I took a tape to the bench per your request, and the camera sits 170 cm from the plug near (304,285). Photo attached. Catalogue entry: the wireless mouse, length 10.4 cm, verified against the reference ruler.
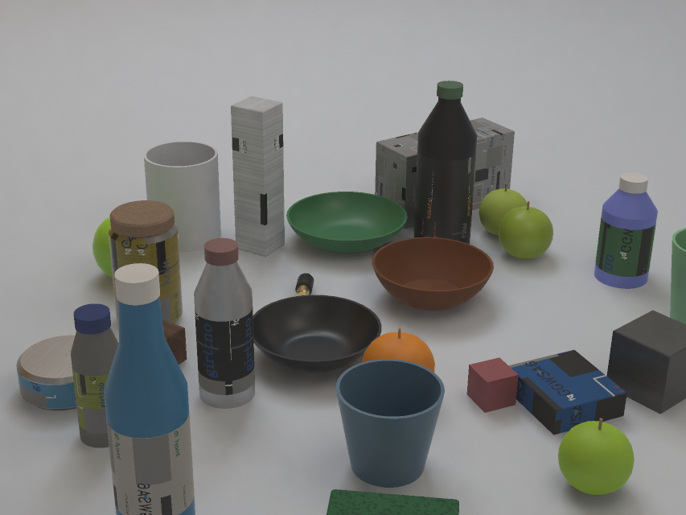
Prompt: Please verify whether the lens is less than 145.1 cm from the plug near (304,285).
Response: nope

